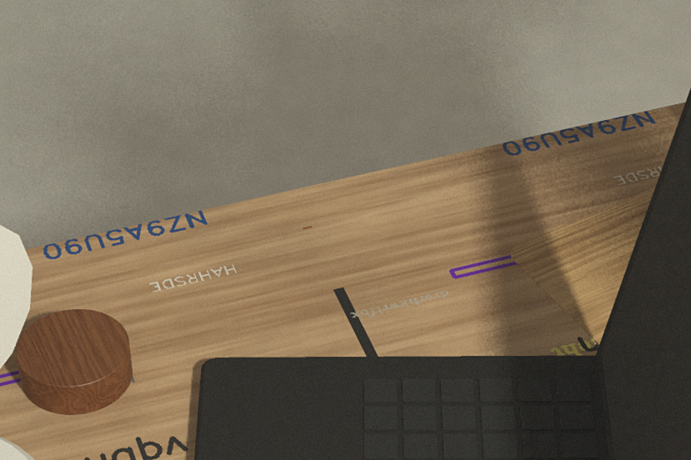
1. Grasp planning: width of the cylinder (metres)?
Approximately 0.056 m
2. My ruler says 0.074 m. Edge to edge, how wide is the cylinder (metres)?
0.074 m
